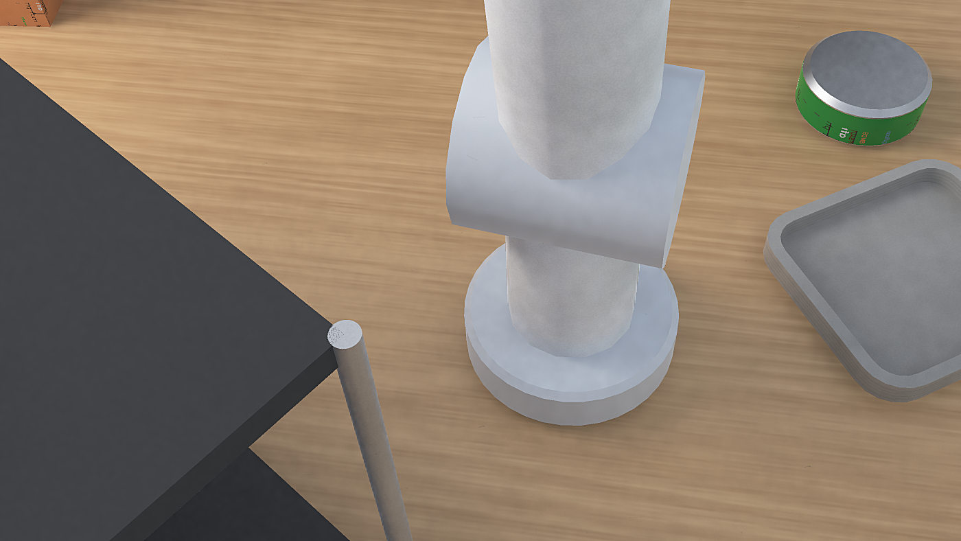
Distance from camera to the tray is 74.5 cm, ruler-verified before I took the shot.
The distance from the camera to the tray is 74.5 cm.
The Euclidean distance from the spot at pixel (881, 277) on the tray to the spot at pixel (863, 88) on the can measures 15.5 cm.
